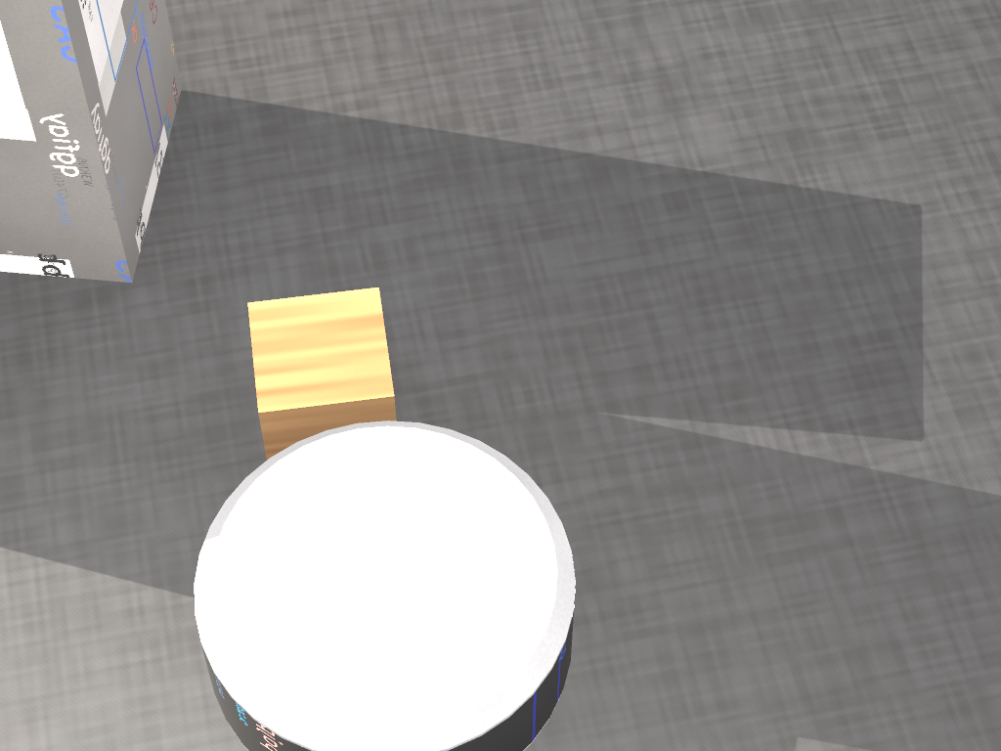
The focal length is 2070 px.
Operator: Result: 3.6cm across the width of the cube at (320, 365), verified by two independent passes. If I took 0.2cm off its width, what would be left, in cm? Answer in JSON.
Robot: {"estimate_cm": 3.4}
